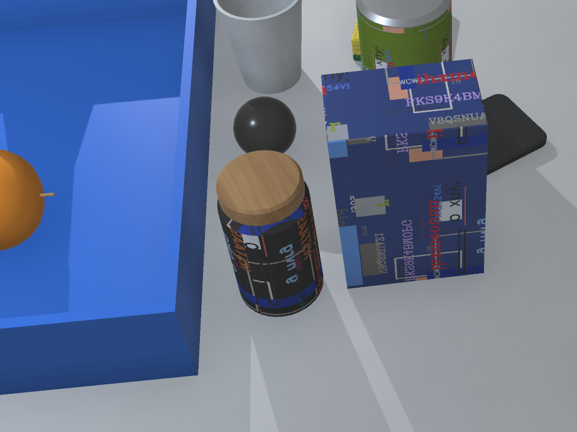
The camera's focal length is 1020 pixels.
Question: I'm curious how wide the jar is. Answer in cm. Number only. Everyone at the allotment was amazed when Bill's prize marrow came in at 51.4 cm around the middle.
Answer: 5.8

